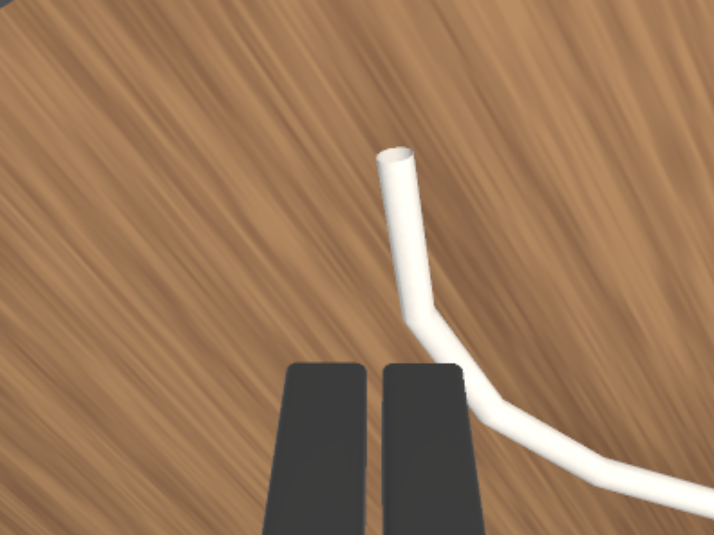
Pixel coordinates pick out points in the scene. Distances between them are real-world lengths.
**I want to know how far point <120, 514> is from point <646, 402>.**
10.6 centimetres

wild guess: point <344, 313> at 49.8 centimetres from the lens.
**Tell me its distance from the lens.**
14.6 centimetres

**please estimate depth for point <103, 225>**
13.9 centimetres

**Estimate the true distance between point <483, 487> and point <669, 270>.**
5.6 centimetres

